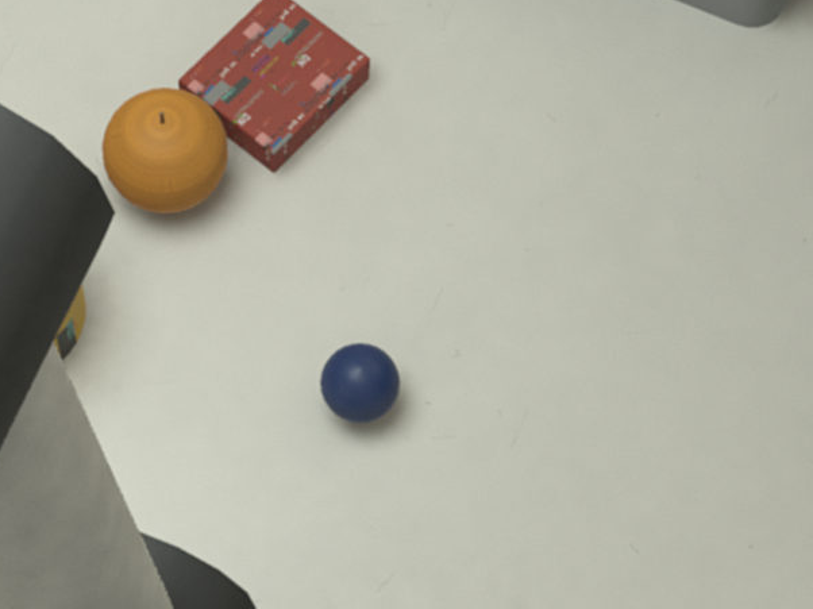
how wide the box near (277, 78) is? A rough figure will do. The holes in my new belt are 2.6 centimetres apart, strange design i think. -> About 9 centimetres
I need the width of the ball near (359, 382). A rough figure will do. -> About 4 centimetres
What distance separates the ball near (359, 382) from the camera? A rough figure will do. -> About 119 centimetres
